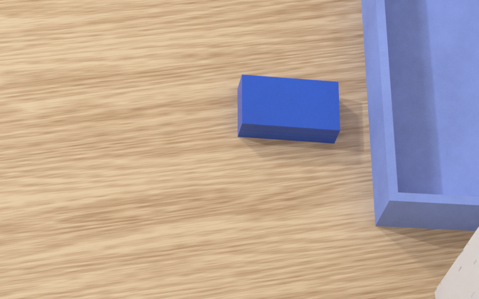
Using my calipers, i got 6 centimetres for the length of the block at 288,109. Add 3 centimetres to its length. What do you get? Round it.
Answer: 9 centimetres.
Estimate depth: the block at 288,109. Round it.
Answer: 92 centimetres.
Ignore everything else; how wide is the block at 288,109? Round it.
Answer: 4 centimetres.
